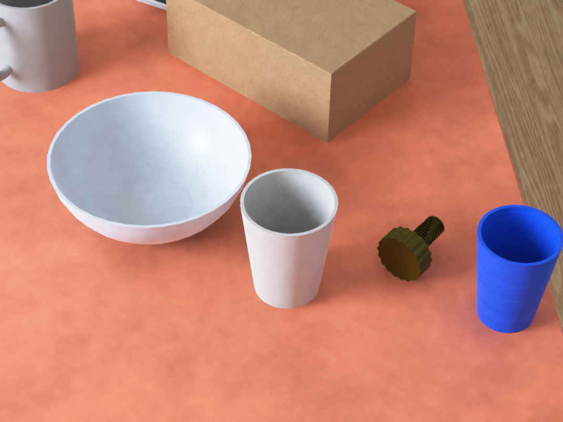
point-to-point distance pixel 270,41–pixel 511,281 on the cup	0.367 metres
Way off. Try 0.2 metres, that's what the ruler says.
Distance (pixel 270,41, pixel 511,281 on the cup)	0.2 metres
